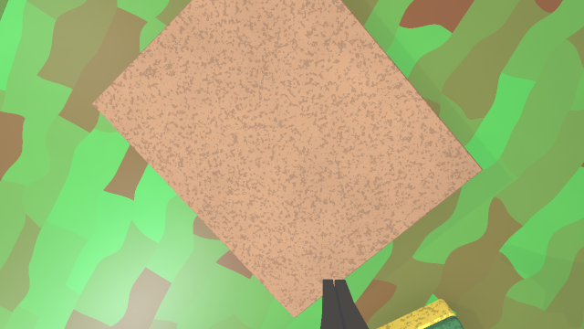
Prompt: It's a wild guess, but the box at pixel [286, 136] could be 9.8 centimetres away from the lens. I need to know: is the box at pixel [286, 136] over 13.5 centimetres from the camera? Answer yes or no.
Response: yes

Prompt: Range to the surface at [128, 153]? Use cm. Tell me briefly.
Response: Around 23.7 centimetres.

